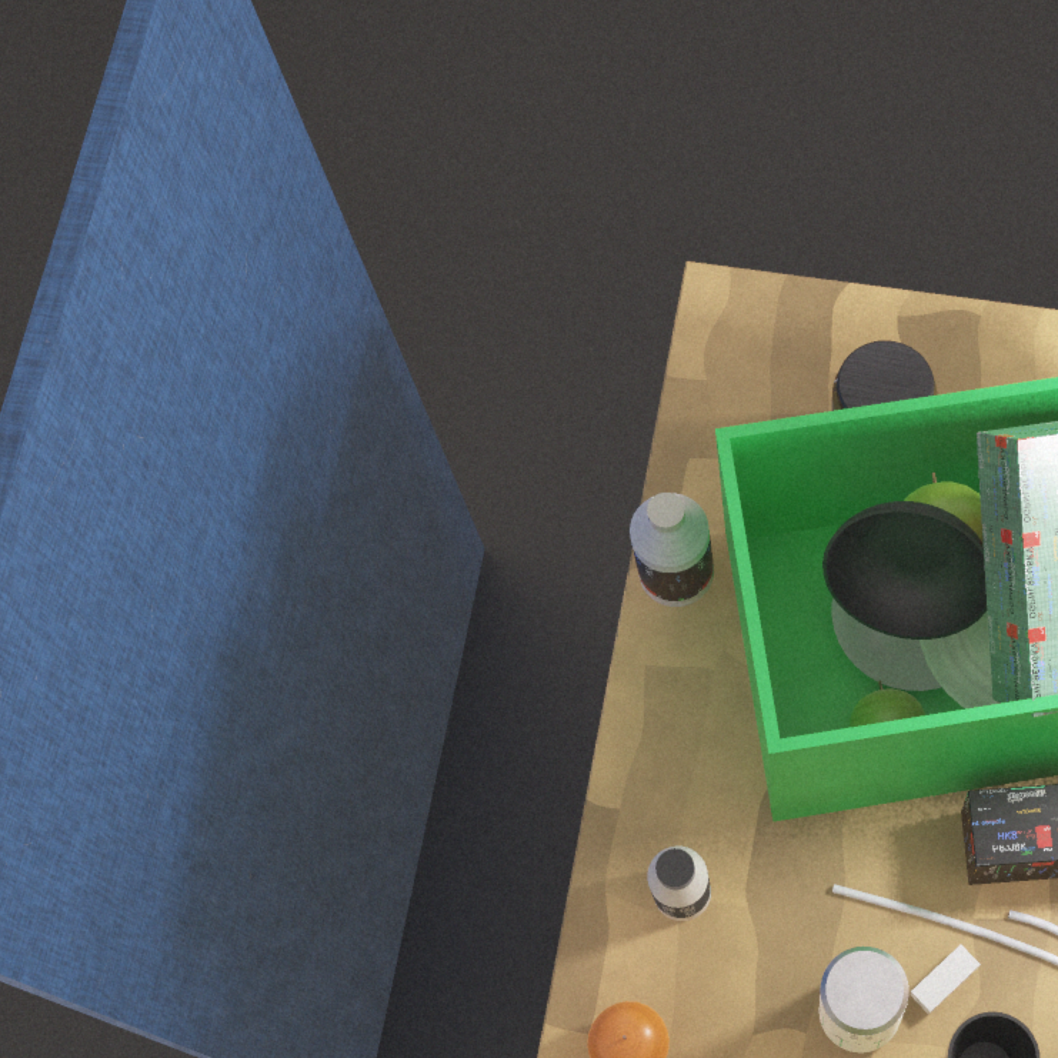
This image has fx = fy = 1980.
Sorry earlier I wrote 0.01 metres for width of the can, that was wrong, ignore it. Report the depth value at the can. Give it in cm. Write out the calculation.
Real span ≈ 6.5 cm
Edges: (820, 999), (907, 999)
Apparent span = 907 - 820 = 87 px
Distance = focal length * real span / apparent span = 1980 * 6.5 / 87 = 147.9 cm
